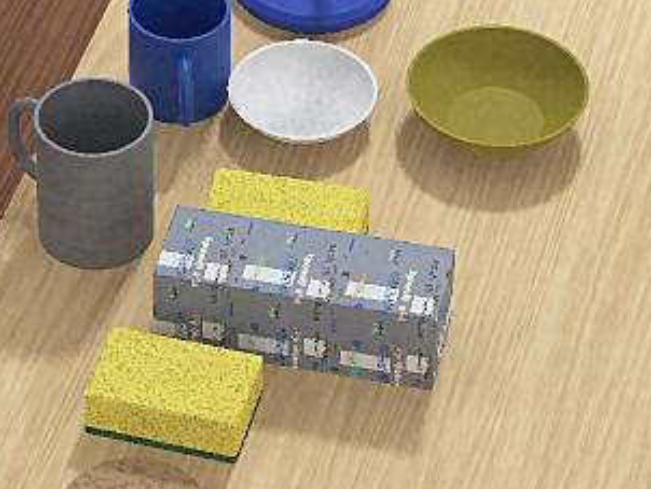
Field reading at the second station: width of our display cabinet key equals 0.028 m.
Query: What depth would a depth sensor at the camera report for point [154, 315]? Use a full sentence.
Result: Seen from the camera, point [154, 315] lies at a depth of 2.42 m.
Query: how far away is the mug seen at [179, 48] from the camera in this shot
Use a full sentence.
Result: The depth of the mug seen at [179, 48] is 2.56 m.
